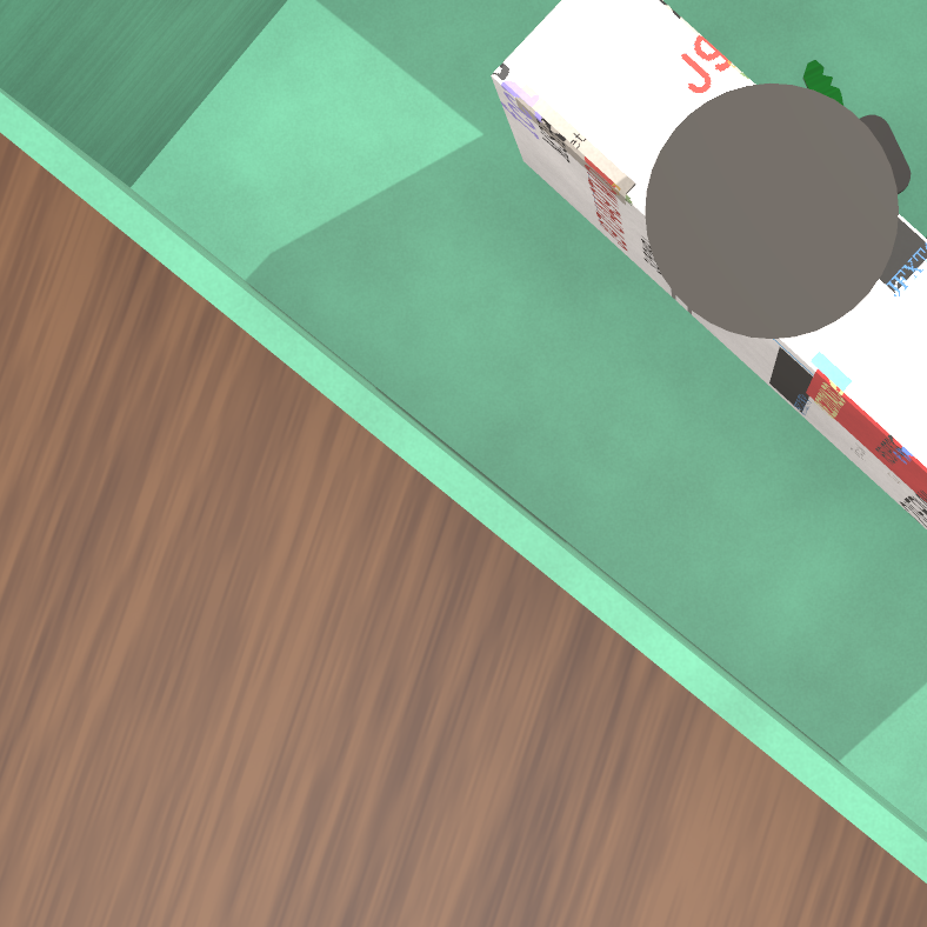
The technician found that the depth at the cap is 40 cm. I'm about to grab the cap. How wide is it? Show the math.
Depth = 40.0 cm (as stated)
Opposite edges: (645, 211), (898, 211)
Size in the image = 898 - 645 = 253 px
Focal length ~ 2120 px
Actual size = depth * size in the image / focal length = 40.0 * 253 / 2120 = 4.8 cm
